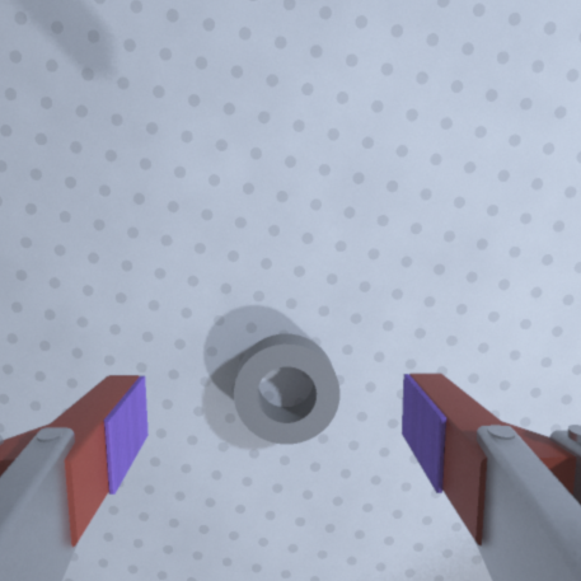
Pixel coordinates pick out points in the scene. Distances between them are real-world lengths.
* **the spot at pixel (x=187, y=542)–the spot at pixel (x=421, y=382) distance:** 22 centimetres
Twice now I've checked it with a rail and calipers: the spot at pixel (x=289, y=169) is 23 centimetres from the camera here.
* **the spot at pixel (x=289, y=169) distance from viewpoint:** 23 centimetres
